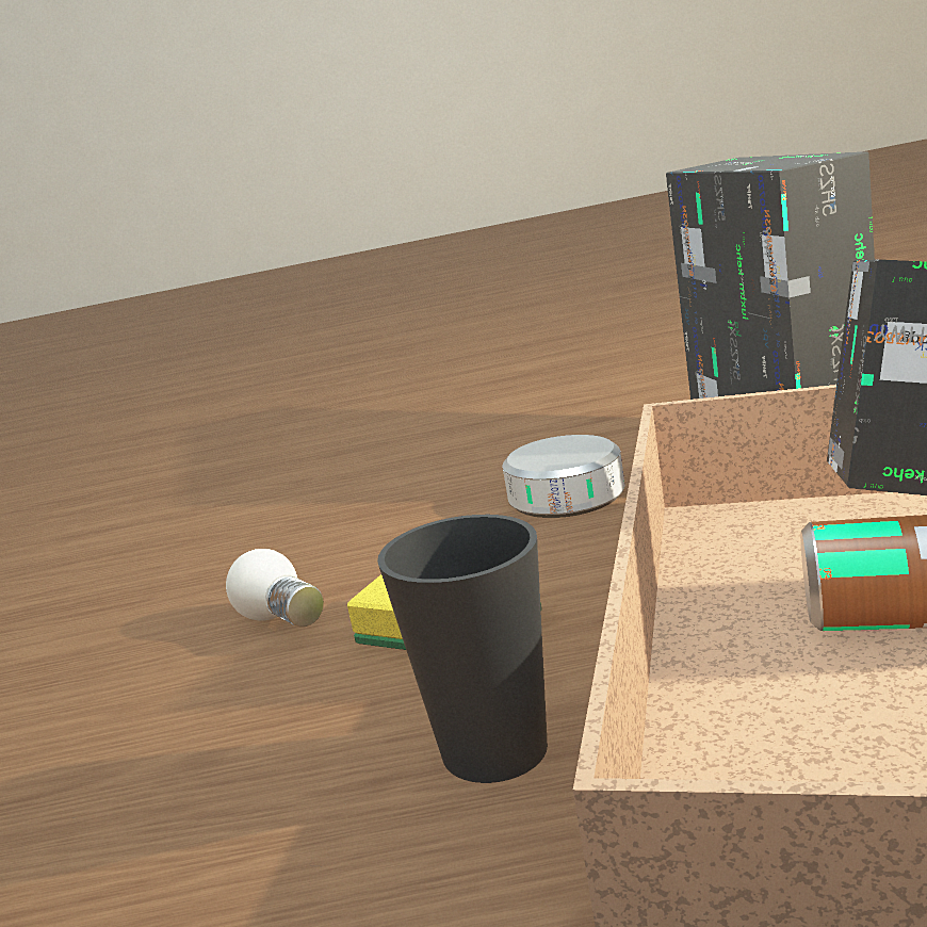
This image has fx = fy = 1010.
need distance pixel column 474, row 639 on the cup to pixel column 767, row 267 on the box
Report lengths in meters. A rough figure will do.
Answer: Around 0.37 m
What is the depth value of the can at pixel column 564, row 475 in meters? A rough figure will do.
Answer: Around 0.69 m
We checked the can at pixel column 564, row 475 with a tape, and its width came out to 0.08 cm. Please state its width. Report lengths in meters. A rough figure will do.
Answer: I think there's been a mix-up: it looks like 0.08 m, not 0.08 cm.
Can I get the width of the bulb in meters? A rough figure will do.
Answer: Around 0.04 m
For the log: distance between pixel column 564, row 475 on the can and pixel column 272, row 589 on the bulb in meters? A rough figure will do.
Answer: Around 0.22 m
